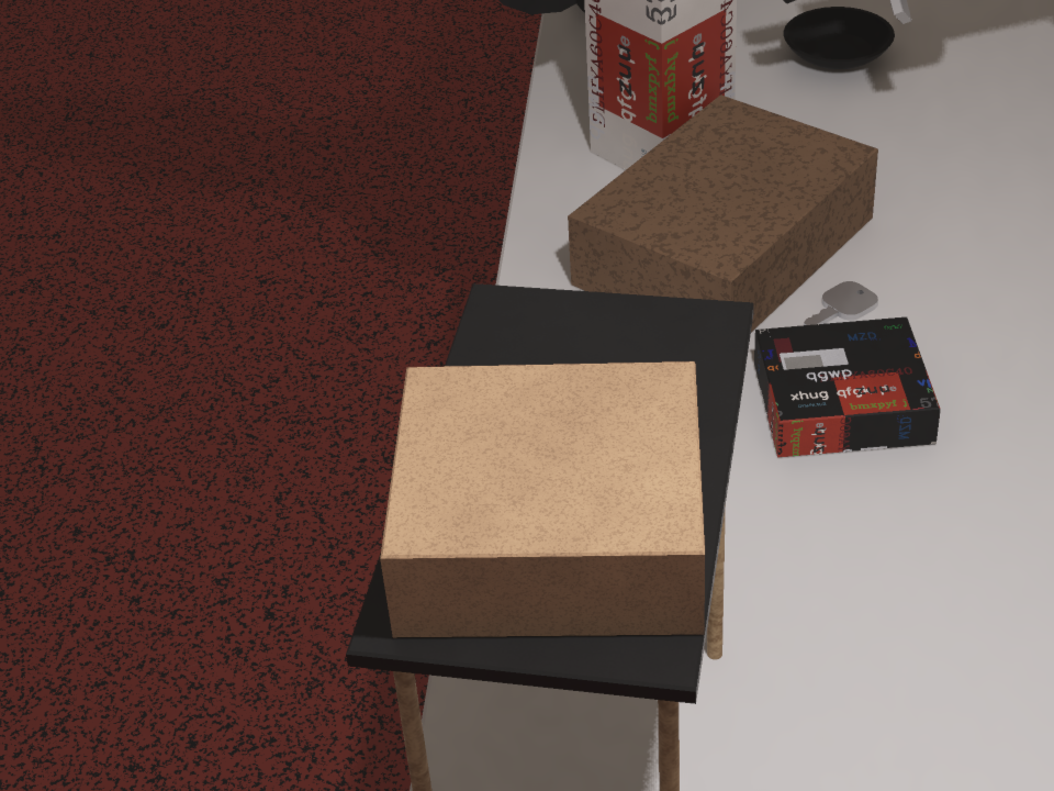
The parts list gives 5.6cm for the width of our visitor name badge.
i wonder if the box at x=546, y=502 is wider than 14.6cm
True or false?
false
